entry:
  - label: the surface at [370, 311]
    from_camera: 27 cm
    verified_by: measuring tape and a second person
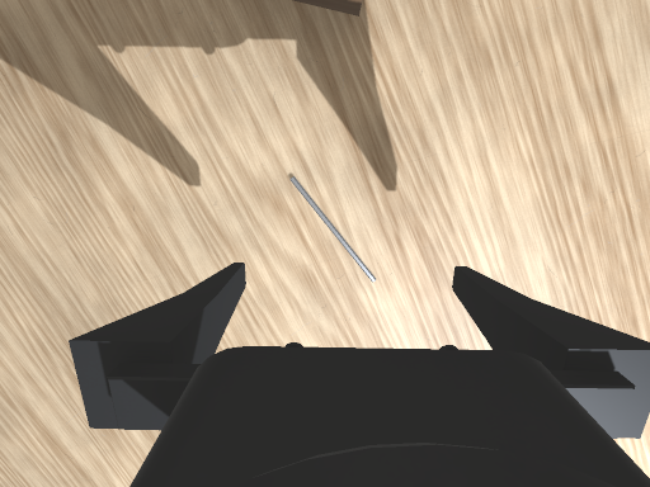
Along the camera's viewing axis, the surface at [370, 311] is 27 cm out.
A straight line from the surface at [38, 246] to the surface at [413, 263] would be 28.4 cm long.
